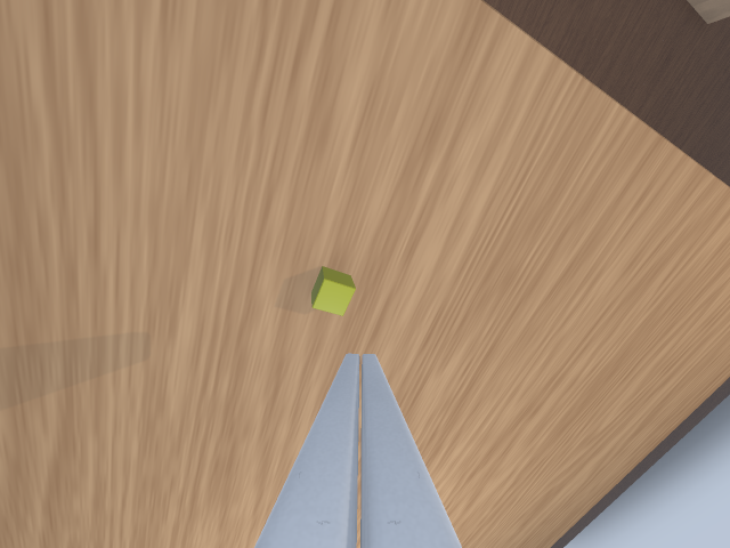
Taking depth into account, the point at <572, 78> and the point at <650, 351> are 0.36 m apart.
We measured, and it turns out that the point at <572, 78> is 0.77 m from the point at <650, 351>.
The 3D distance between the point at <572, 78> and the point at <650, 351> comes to 0.77 m.
